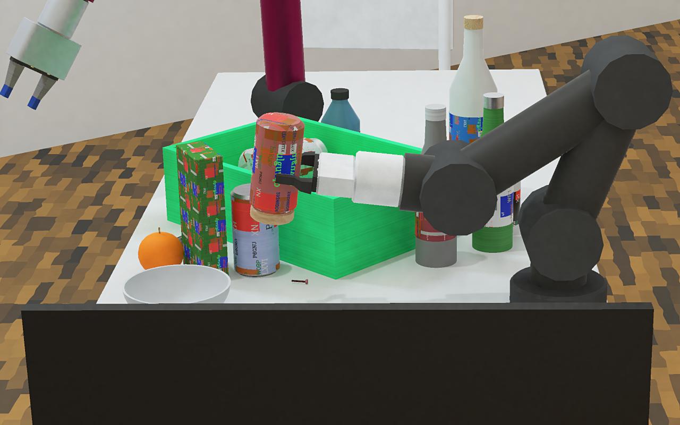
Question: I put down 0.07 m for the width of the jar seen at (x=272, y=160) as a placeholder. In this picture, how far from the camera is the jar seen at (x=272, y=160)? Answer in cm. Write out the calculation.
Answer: Actual span ~ 6.1 cm
Endpoints: (252, 166), (299, 171)
Apparent span = sqrt((299 - 252)**2 + (171 - 166)**2) = 47 px
Focal length ~ 1520 px
Distance = focal length * actual span / apparent span = 1520 * 6.1 / 47 = 197.3 cm
